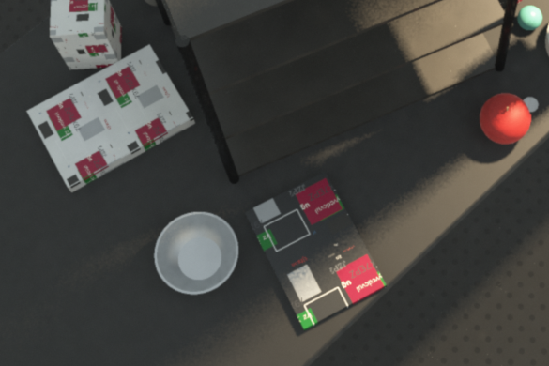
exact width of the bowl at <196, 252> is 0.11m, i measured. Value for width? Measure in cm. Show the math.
True span ≈ 11.0 cm (as stated)
There's nothing to calculate: the width is 11.0 cm.
